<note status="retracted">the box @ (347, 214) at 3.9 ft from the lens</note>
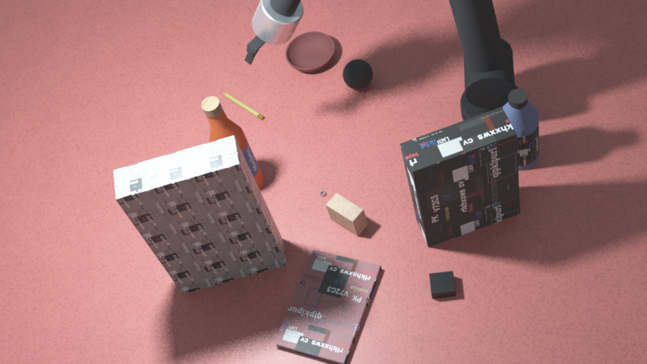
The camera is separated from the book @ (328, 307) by 4.9 ft.
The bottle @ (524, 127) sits 4.9 ft from the camera.
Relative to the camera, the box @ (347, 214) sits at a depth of 5.1 ft.
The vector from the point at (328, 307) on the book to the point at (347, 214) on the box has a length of 0.5 ft.
